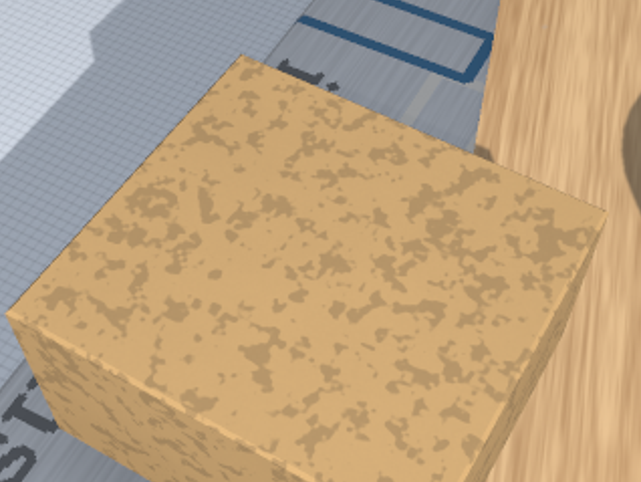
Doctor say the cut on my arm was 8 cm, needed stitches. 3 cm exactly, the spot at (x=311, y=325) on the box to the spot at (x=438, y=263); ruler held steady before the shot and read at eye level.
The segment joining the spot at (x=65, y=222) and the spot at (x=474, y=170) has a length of 100 cm.
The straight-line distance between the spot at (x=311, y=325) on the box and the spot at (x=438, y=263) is 3 cm.
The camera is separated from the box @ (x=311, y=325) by 20 cm.
